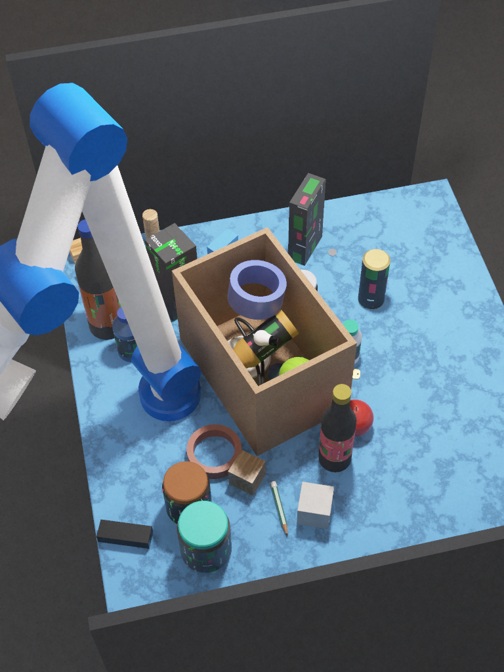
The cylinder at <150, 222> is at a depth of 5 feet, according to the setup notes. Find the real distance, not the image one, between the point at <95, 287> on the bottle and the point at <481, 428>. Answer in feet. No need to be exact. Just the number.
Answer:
2
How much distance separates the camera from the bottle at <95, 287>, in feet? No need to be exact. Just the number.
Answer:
5
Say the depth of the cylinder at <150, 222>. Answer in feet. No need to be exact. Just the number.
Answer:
5
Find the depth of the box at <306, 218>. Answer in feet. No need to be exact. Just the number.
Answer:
5
